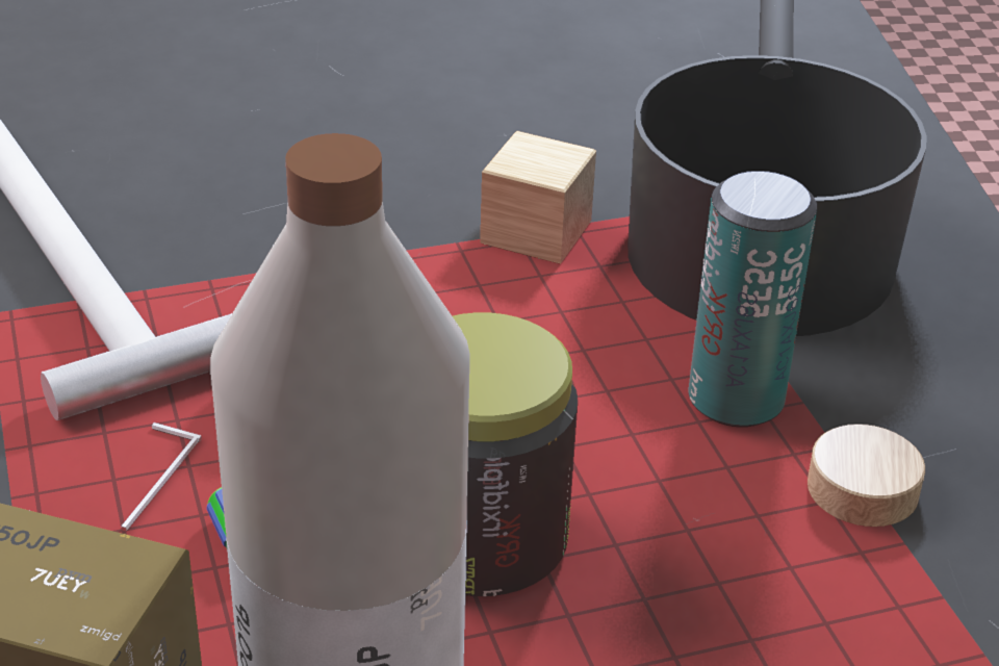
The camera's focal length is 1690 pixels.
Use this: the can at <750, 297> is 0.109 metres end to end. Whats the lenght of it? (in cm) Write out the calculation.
True size ≈ 10.9 cm (your figure)
So the length is 10.9 cm.
